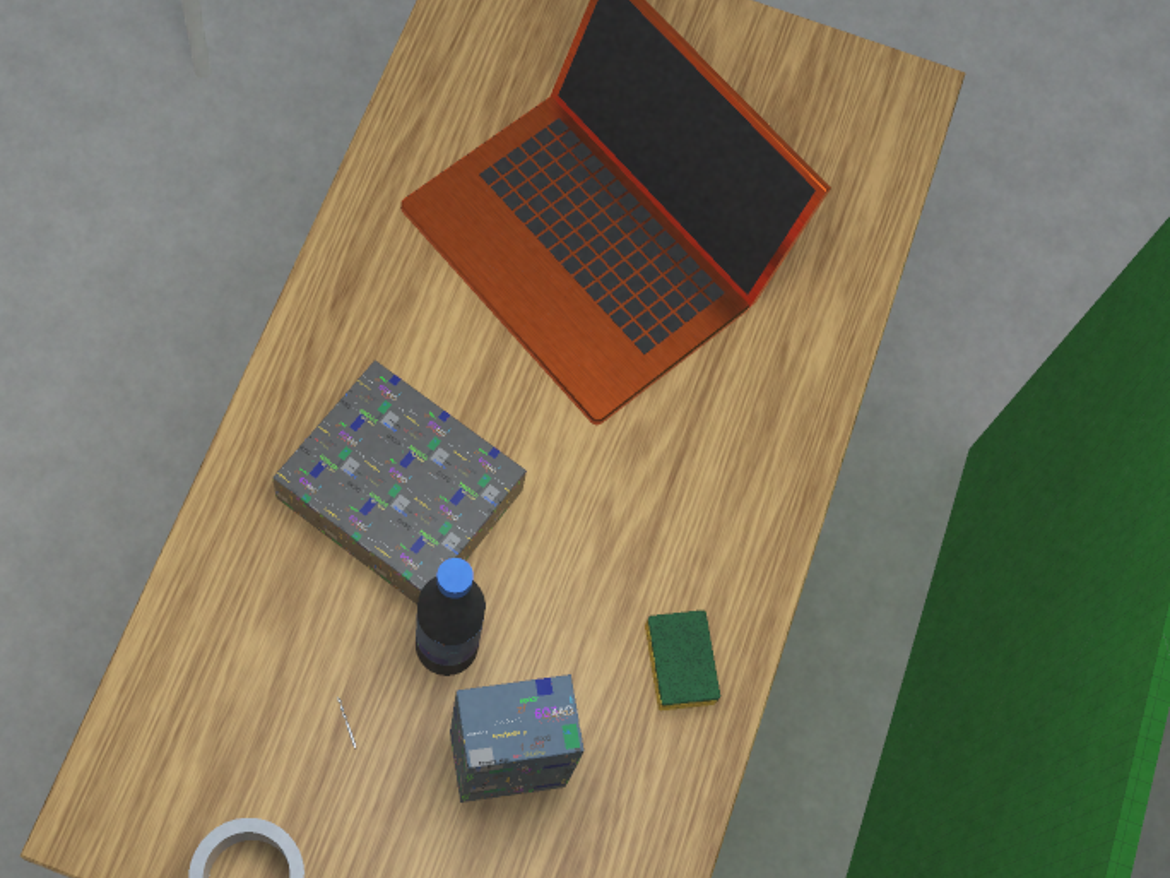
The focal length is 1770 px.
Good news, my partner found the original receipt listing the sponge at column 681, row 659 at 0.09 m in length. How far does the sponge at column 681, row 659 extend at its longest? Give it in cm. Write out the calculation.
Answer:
Physical size ≈ 9.0 cm, as given
No estimate is needed, so the answer is 9.0 cm.
